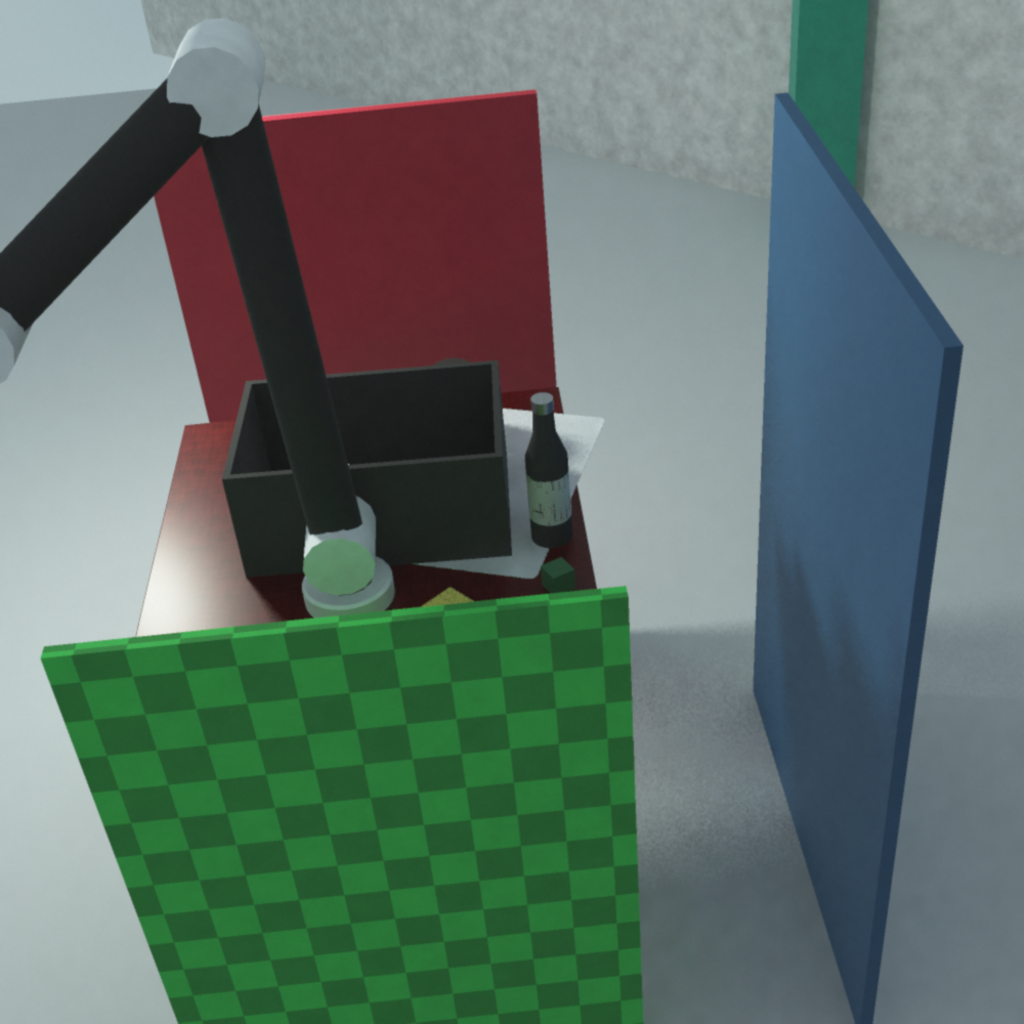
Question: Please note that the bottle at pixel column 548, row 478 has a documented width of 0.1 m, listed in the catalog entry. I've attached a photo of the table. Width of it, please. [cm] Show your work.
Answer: Real span: about 10.0 cm (your figure)
No estimate is needed, so the answer is 10.0 cm.
